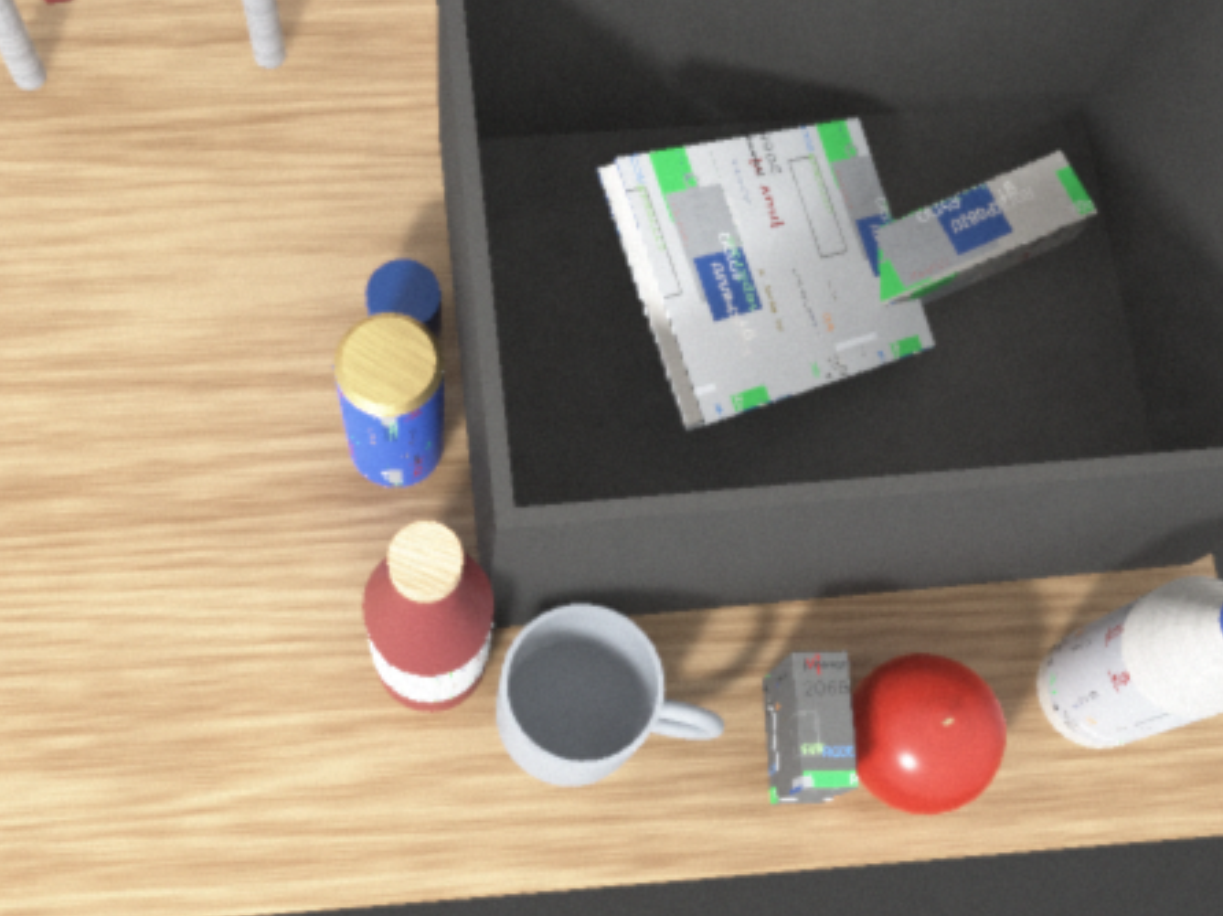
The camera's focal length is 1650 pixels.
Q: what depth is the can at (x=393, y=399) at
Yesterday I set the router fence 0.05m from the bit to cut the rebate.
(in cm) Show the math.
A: Real size ≈ 4.9 cm
Endpoints: (341, 400), (442, 400)
Apparent size = 442 − 341 = 101 px
Distance = focal length × real size / apparent size = 1650 × 4.9 / 101 = 80.0 cm
